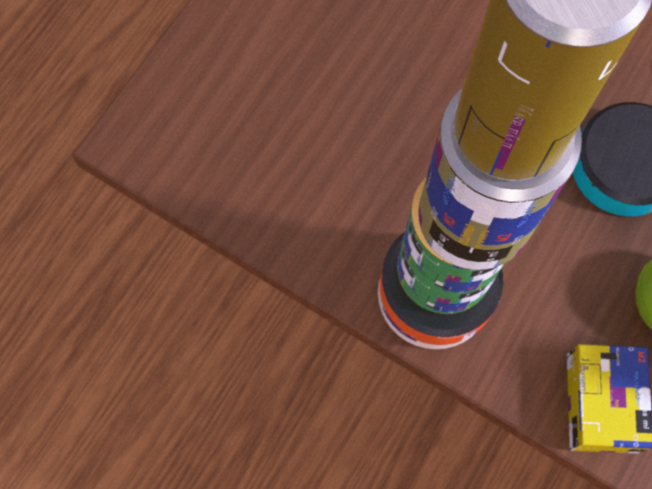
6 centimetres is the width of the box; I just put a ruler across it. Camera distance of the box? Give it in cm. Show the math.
Actual size ≈ 6.0 cm (as stated)
Edge pixels: (568, 400), (649, 397)
Size in pixels = sqrt((649 - 568)^2 + (400 - 397)^2) = 81 px
Focal length ≈ 1020 px
Distance = focal length * actual size / size in pixels = 1020 * 6.0 / 81 = 75.6 cm
